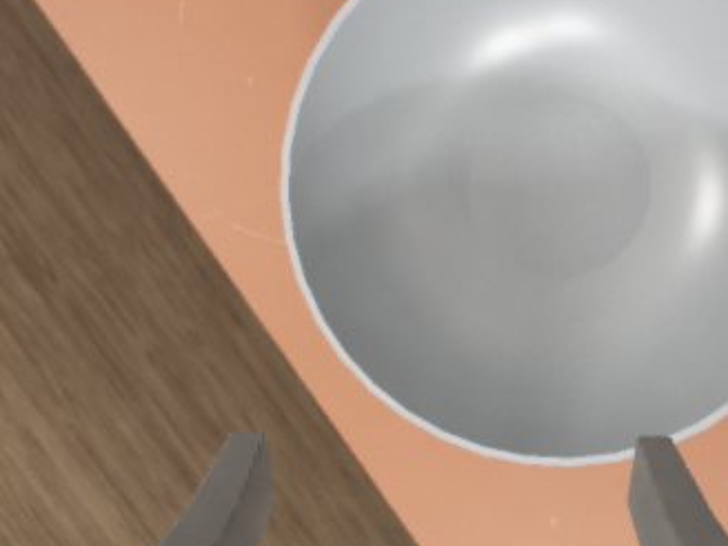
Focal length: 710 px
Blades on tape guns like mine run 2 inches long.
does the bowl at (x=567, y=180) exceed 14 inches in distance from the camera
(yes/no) No.
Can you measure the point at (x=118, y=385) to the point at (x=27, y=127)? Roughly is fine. Roughly 13 inches.
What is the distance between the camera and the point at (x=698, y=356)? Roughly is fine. 10 inches from the camera.
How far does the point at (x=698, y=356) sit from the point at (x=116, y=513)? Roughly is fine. I'd say 22 inches.
